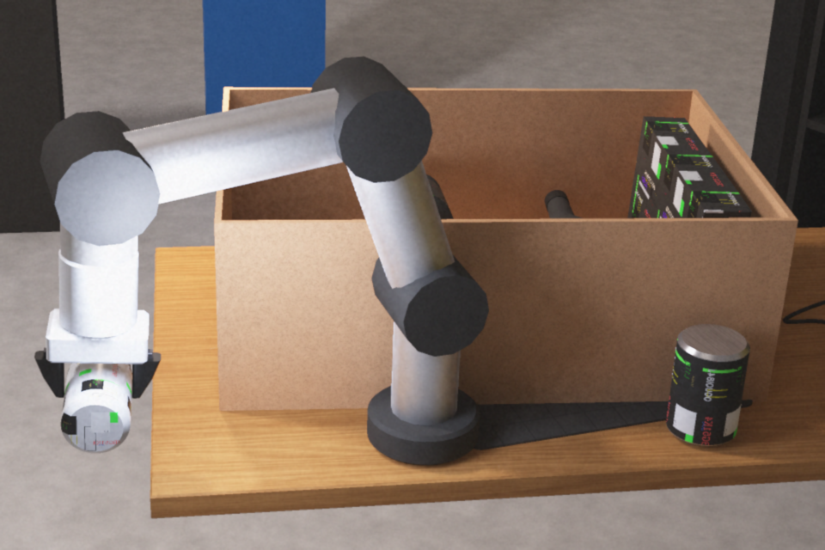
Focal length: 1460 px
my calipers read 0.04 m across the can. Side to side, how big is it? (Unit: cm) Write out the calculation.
Physical span ≈ 4.0 cm, as given
There's nothing to calculate: the width is 4.0 cm.
